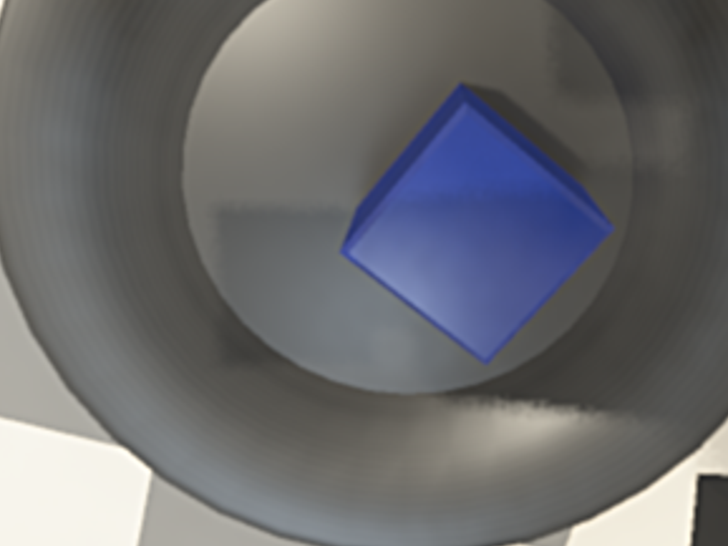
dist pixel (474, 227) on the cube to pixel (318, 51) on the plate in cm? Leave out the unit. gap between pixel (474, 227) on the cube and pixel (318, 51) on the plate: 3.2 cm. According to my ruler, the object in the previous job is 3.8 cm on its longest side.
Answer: 3.2
